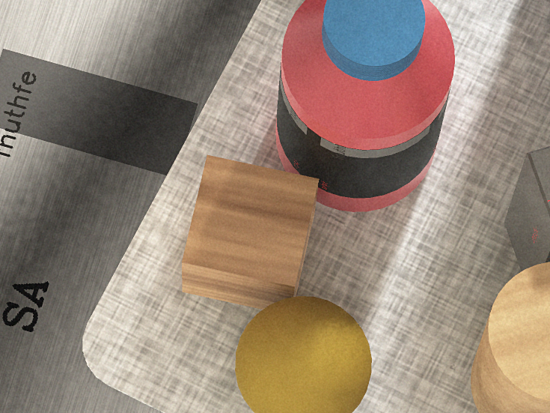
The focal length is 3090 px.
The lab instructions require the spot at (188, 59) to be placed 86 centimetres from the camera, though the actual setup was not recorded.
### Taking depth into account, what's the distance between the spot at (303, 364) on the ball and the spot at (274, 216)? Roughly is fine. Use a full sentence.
Taking depth into account, the spot at (303, 364) on the ball and the spot at (274, 216) are 5 centimetres apart.

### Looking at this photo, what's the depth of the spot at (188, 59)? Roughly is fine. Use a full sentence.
The depth of the spot at (188, 59) is 102 centimetres.

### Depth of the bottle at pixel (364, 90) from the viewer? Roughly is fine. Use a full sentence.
The camera is separated from the bottle at pixel (364, 90) by 92 centimetres.

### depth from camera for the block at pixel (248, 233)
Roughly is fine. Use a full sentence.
The block at pixel (248, 233) sits 96 centimetres from the camera.

